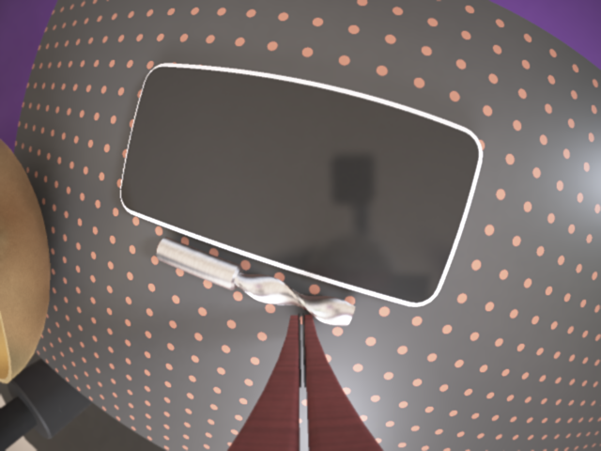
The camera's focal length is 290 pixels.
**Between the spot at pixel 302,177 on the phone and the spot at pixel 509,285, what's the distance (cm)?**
10.1 cm.

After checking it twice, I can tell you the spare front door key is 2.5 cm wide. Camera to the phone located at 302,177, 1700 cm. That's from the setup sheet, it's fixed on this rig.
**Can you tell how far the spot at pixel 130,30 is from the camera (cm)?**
11.6 cm.

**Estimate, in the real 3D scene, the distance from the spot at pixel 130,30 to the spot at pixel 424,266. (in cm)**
18.6 cm.

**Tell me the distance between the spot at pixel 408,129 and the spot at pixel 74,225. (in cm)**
18.3 cm.

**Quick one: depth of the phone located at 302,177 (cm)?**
1700 cm can't be right. It looks like about 10.4 cm.

